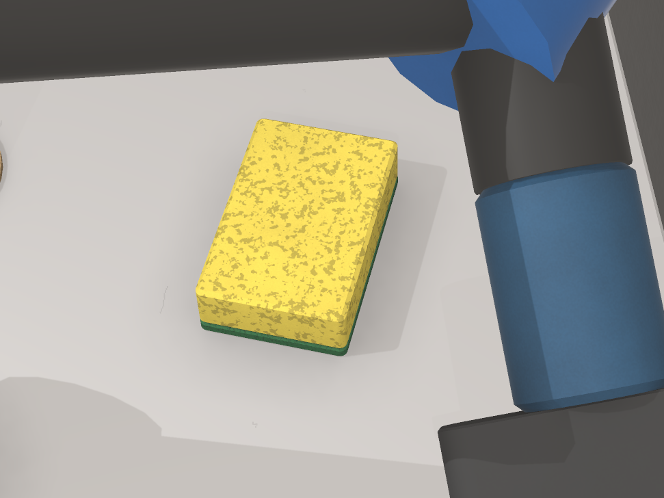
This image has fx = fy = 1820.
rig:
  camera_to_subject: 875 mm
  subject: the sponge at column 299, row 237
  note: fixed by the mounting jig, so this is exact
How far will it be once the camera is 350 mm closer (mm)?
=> 525
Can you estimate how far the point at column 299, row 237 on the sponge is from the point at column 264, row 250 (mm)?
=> 18
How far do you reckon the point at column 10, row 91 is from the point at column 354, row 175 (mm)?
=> 208
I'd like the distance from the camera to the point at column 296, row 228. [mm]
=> 878
